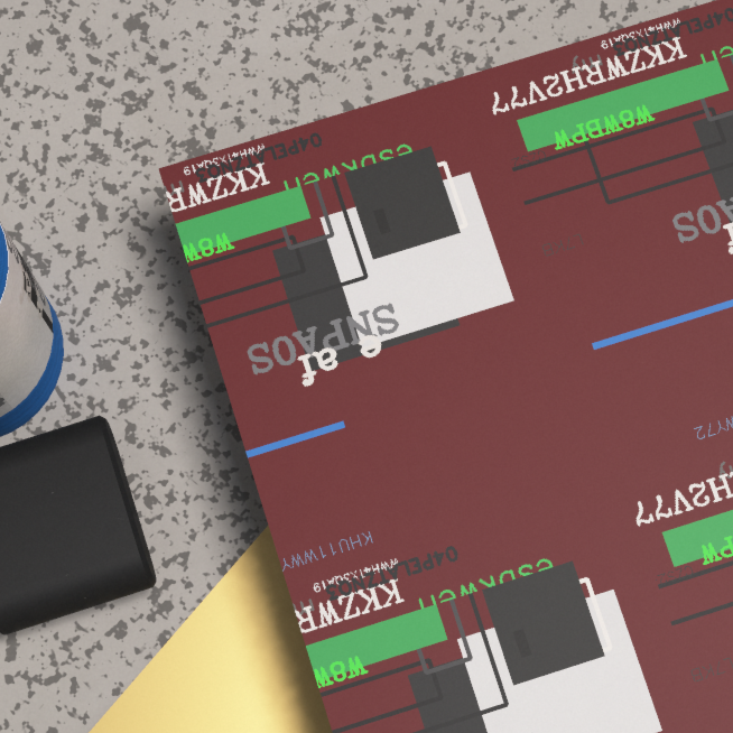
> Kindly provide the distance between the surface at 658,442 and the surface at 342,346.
~7.1 centimetres
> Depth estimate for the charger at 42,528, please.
45.9 centimetres or so.
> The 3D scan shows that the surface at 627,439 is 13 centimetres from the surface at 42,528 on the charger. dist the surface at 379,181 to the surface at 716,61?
It comes to 8 centimetres.
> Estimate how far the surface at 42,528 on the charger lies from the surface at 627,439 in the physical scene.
Based on your figure, 13 centimetres.
